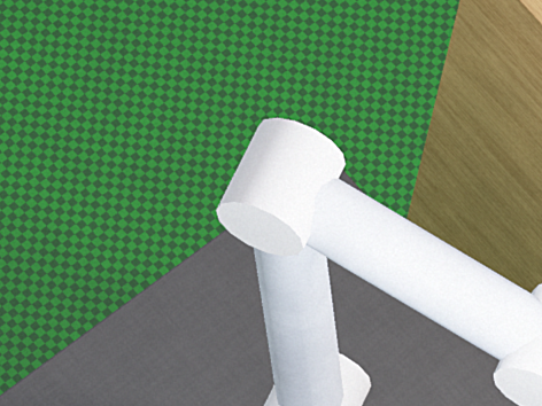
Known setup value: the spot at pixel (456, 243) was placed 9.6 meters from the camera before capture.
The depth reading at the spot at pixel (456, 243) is 9.6 meters.
